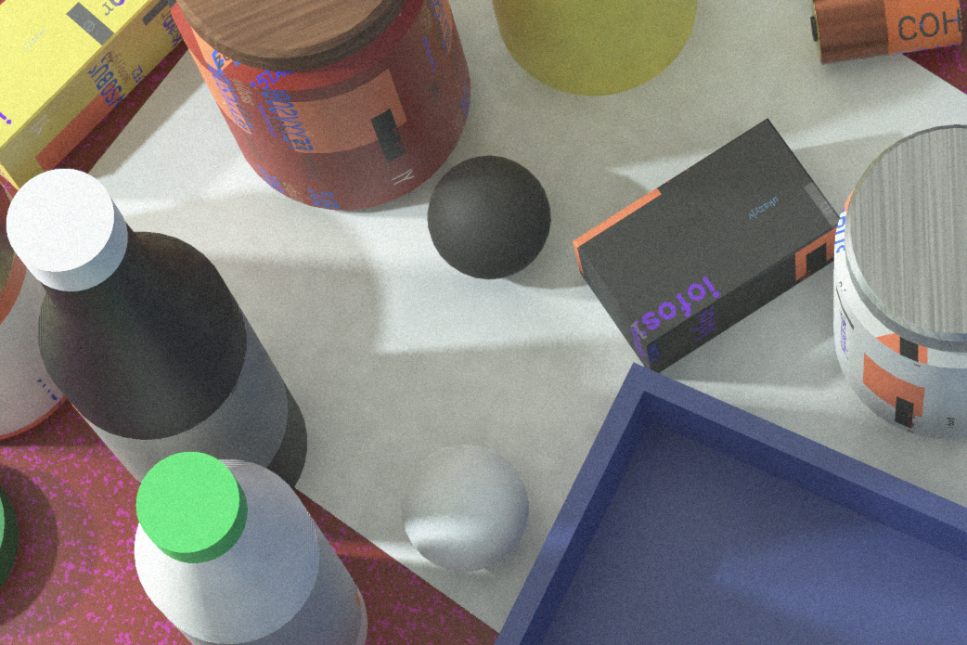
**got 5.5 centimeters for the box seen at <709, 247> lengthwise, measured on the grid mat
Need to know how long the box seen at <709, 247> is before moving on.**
5.5 centimeters.

